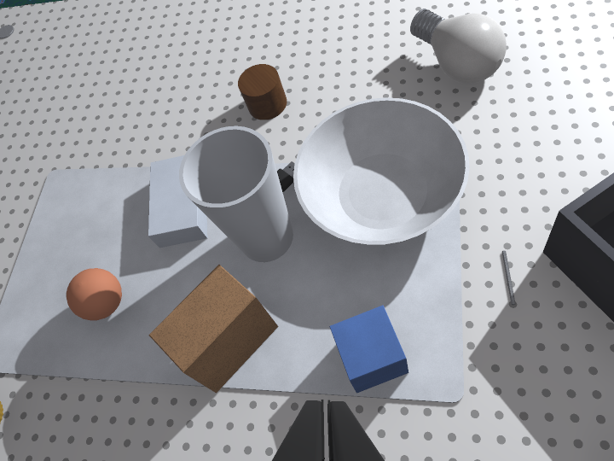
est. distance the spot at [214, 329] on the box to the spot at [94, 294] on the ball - 12.5 cm
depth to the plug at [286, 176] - 49.5 cm
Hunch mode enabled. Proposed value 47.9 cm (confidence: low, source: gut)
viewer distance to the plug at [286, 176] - 49.5 cm
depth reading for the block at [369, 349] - 37.5 cm
